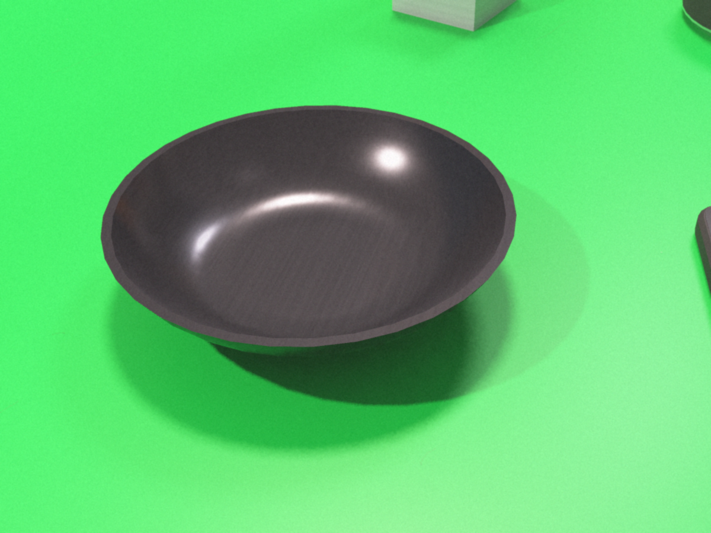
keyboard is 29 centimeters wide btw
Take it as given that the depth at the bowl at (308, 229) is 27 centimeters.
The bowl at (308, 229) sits 27 centimeters from the camera.
